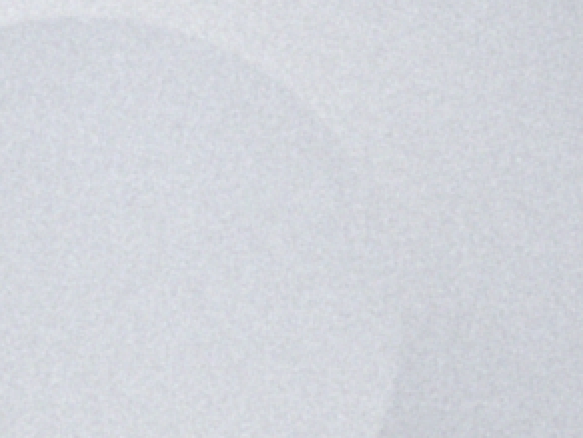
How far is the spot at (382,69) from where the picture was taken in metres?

approximately 0.187 metres

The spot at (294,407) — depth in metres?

approximately 0.205 metres

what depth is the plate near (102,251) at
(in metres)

approximately 0.191 metres

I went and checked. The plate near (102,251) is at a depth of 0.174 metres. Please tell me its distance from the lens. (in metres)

0.174 metres

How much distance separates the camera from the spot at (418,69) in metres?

approximately 0.17 metres

